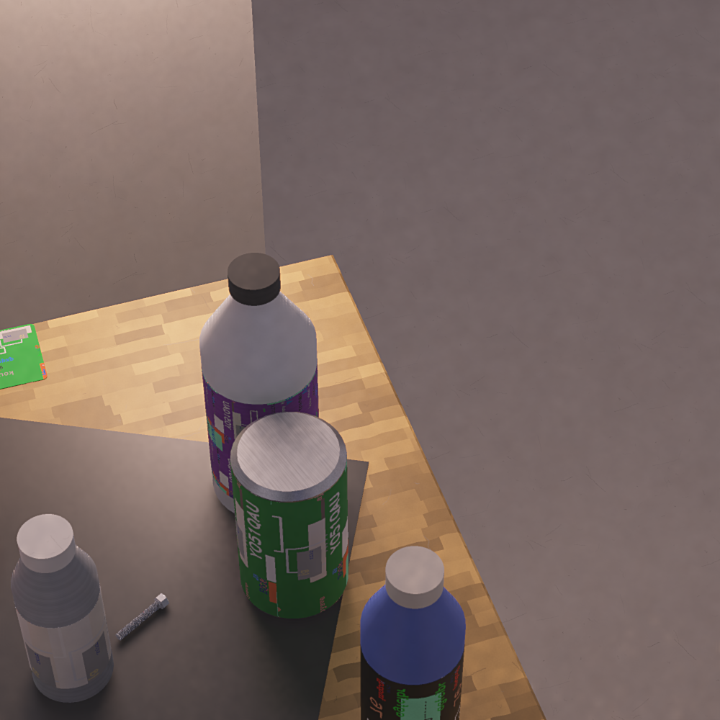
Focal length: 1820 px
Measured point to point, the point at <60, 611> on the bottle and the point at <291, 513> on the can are 0.137 m apart.
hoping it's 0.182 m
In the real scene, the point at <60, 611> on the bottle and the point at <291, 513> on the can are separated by 0.137 m, point to point.
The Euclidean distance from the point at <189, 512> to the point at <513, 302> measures 1.465 m.
